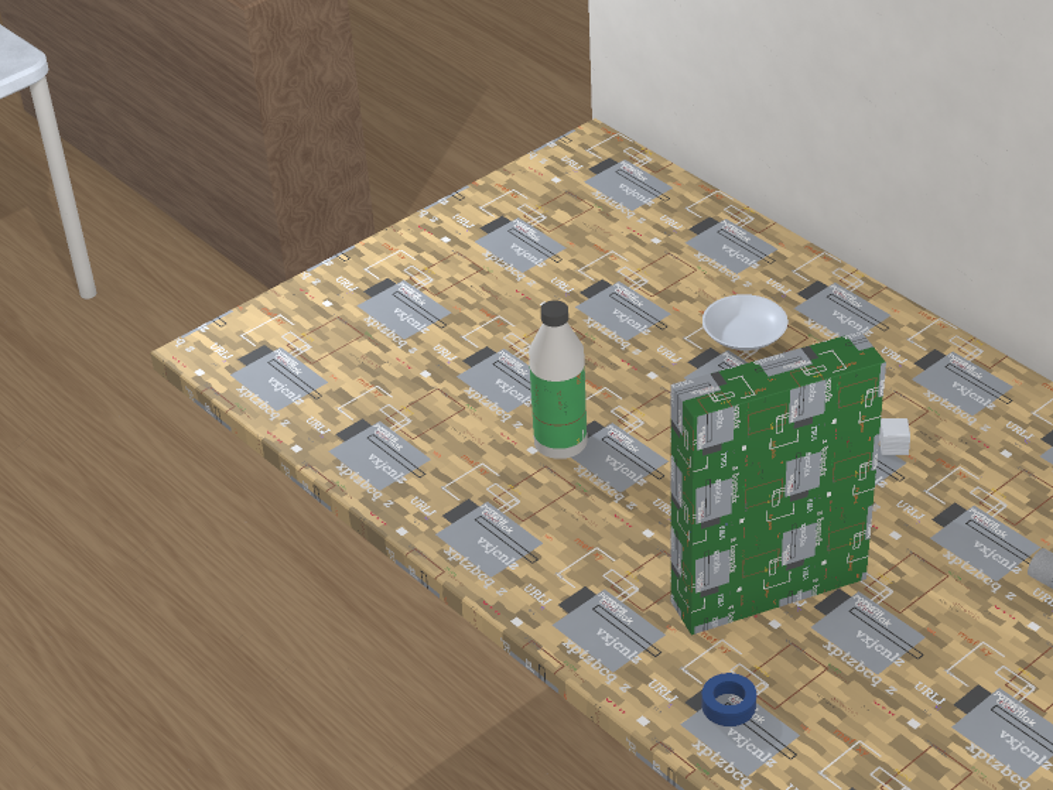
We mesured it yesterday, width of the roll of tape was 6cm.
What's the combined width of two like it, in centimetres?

12cm.

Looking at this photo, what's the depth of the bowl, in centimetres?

Roughly 293cm.

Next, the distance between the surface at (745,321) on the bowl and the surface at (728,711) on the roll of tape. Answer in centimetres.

Roughly 74cm.

